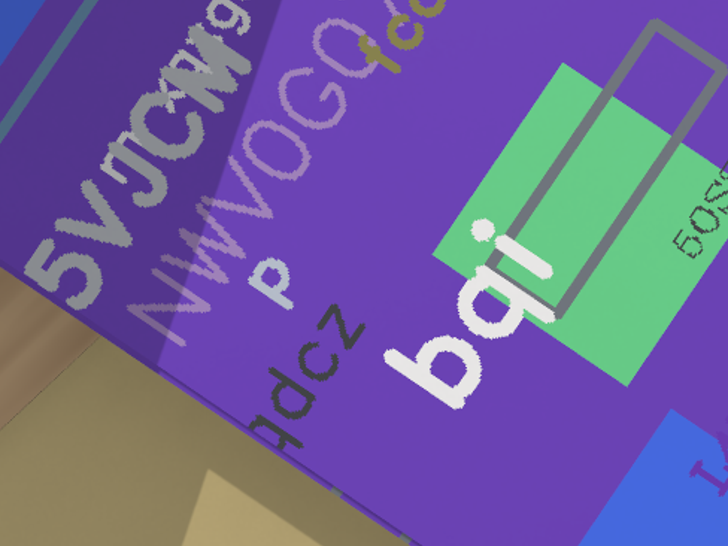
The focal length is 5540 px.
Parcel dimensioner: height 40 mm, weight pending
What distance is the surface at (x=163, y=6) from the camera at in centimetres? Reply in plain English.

The z-distance from the camera to the surface at (x=163, y=6) is 80.6 centimeters.

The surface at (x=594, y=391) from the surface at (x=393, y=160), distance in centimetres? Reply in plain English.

Between the surface at (x=594, y=391) and the surface at (x=393, y=160), the distance is 4.5 centimeters.

